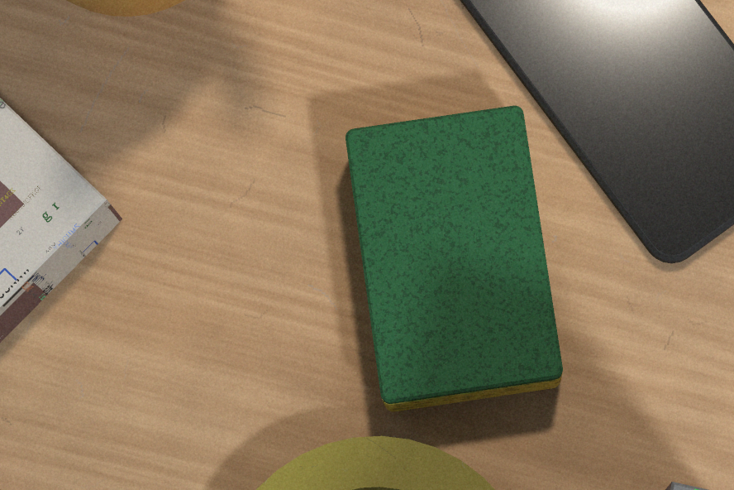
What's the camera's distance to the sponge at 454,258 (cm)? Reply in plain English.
85.7 cm or so.
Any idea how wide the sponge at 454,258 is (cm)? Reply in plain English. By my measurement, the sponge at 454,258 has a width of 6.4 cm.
6.4 cm
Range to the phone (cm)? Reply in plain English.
Depth: 90.1 cm.
